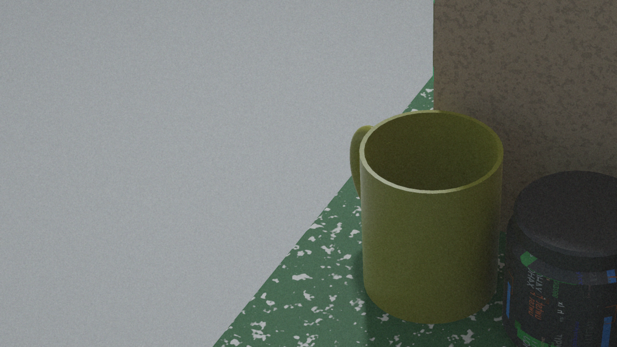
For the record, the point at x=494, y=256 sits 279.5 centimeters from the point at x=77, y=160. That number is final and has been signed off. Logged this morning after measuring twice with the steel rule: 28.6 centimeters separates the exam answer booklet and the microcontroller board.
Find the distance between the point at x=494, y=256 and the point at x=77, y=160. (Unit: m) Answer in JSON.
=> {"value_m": 2.795}
